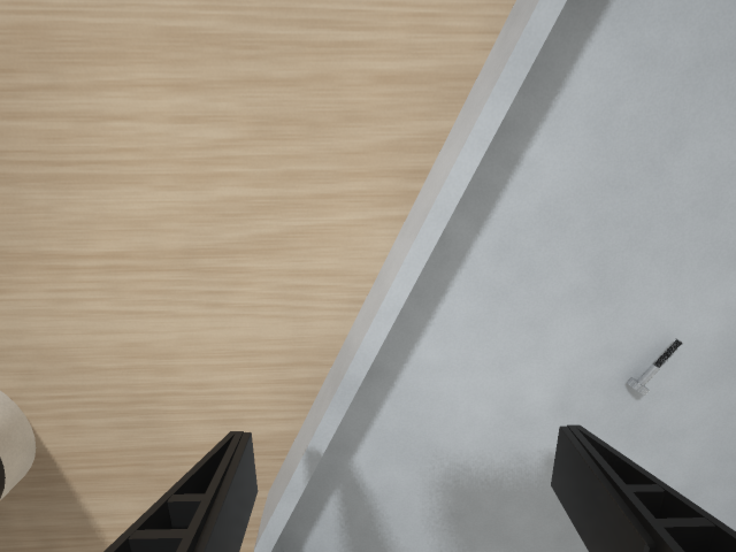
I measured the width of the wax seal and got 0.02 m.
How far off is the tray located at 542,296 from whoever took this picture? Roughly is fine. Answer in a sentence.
Measured from the camera, the tray located at 542,296 is 0.14 m away.

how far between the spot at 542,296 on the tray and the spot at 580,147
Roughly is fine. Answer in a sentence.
The spot at 542,296 on the tray and the spot at 580,147 are 0.05 m apart.

